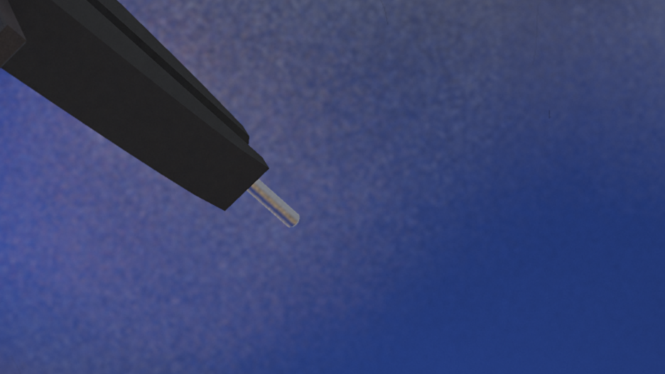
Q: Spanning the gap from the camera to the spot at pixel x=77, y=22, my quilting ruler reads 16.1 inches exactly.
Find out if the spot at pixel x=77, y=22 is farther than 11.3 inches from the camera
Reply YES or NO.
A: YES
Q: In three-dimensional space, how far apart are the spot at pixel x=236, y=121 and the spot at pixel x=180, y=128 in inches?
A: 1.7 inches
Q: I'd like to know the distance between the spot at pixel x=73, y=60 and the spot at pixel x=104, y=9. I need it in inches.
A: 1.6 inches
